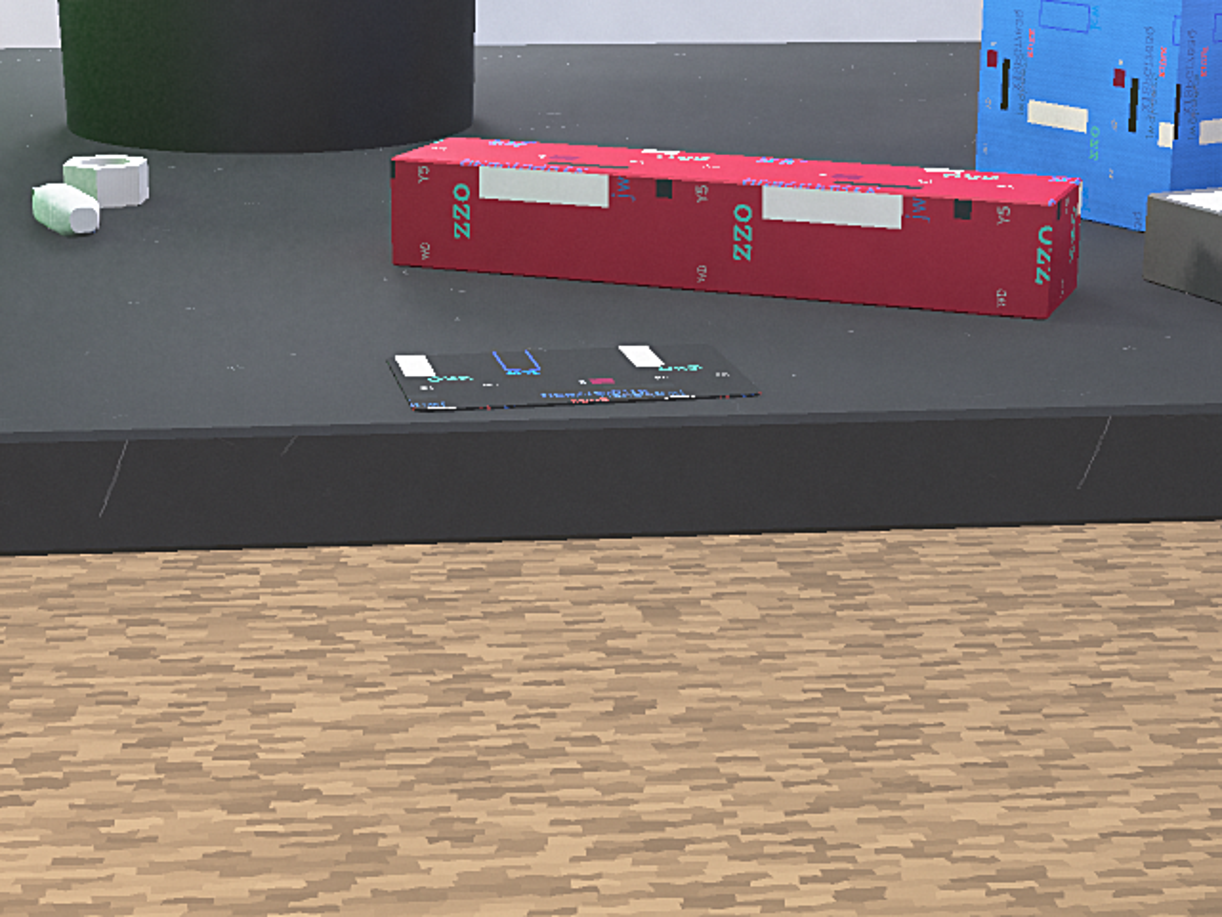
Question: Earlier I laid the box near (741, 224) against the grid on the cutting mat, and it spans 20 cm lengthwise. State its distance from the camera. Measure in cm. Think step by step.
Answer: Real size ≈ 20.0 cm (as stated)
Edges: (393, 204), (1077, 250)
Size in the image = √((1077 − 393)² + (250 − 204)²) = 686 px
Focal length ≈ 2570 px
Depth = focal length × real size / size in the image = 2570 × 20.0 / 686 = 74.9 cm
